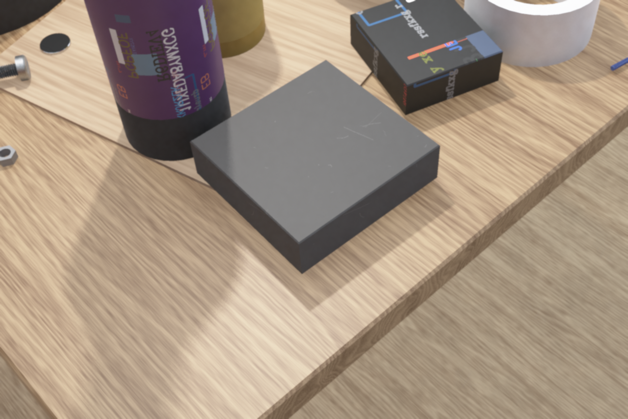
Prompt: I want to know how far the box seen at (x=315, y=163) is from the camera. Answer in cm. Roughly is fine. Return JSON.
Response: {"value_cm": 55}

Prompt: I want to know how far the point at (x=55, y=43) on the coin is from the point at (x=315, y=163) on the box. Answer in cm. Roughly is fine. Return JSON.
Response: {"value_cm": 26}

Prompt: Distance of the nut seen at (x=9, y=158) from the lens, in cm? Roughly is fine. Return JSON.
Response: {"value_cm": 60}

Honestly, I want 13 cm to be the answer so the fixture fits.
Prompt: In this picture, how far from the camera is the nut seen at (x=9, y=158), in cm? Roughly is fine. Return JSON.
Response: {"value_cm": 60}

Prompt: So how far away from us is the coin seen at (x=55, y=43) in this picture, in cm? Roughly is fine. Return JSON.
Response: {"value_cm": 68}

